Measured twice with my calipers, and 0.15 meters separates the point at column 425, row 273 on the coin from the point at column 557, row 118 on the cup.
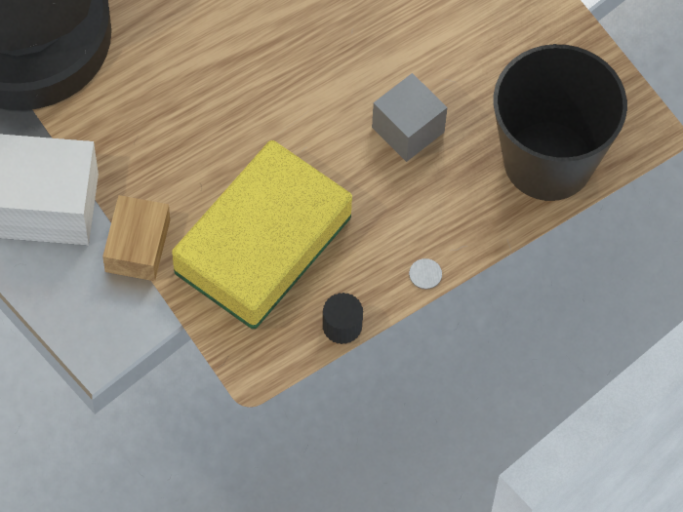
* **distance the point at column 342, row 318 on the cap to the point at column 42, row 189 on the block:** 0.22 meters.
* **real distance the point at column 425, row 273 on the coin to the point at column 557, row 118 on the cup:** 0.15 meters.
